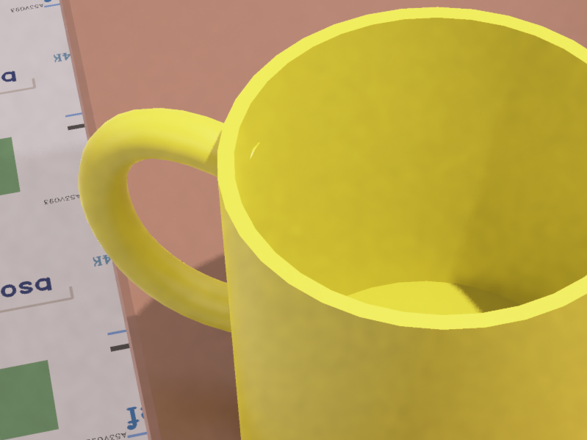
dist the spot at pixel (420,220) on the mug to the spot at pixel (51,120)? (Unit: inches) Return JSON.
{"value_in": 52.2}

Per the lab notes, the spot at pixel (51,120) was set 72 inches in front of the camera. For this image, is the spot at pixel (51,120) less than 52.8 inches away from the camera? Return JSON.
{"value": false}

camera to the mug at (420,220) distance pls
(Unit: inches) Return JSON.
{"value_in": 16.3}

